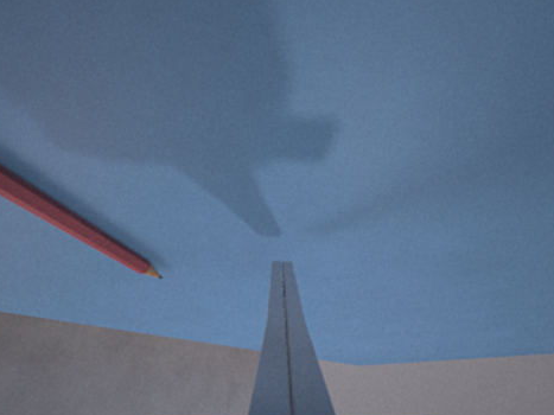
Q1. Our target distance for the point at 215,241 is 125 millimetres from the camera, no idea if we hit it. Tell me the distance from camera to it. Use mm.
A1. 147 millimetres

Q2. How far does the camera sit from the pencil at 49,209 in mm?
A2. 111 millimetres

